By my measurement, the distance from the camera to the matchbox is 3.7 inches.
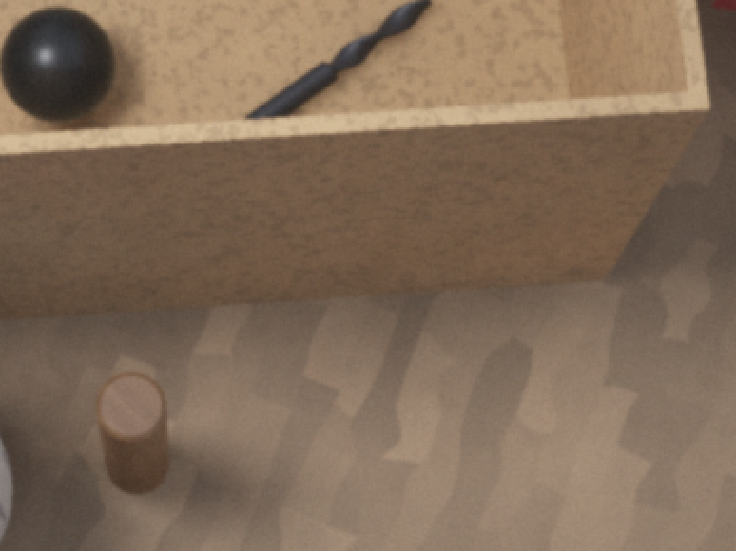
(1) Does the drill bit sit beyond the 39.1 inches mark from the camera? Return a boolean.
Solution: False
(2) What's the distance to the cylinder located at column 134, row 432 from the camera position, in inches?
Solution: 27.1
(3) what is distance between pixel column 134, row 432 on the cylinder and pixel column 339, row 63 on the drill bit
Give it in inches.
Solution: 6.5
